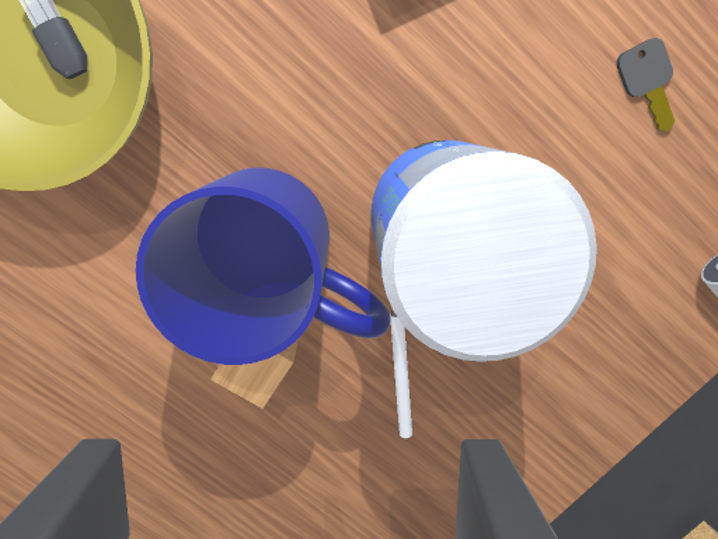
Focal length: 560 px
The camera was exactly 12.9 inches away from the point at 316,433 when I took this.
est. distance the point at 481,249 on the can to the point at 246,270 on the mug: 5.9 inches
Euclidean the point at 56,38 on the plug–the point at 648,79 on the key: 11 inches
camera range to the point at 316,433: 12.9 inches
